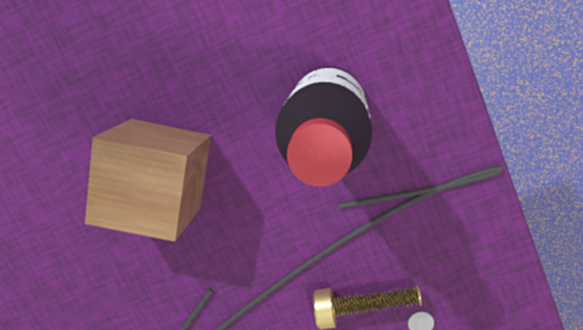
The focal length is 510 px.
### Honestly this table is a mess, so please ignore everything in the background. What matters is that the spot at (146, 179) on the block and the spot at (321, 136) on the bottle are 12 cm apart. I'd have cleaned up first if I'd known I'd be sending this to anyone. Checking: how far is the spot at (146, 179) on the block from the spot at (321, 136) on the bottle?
12 cm

